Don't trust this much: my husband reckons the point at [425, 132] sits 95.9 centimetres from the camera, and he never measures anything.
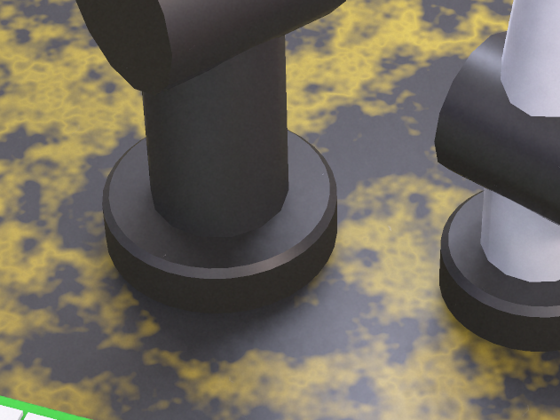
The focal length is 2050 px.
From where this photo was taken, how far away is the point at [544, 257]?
107.5 centimetres
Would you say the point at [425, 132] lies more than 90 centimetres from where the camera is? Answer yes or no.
Yes
